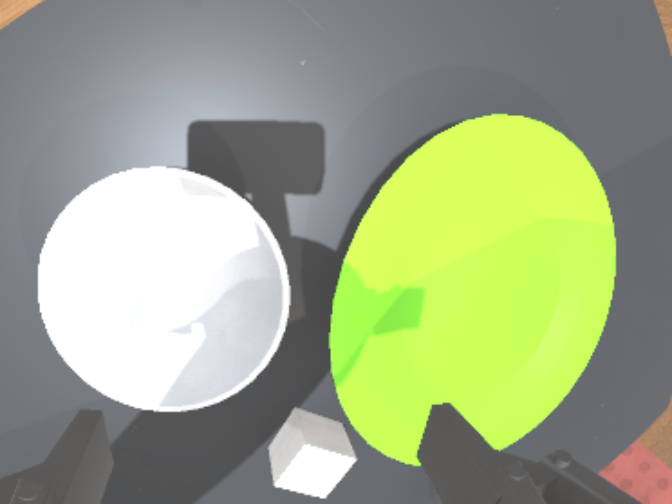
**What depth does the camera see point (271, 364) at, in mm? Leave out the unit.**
199

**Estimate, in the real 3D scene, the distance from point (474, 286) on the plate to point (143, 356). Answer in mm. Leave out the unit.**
186

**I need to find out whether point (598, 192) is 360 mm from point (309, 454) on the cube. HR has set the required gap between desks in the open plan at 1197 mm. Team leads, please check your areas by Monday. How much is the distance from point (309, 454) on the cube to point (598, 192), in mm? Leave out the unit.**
236

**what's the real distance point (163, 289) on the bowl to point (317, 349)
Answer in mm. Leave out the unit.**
87

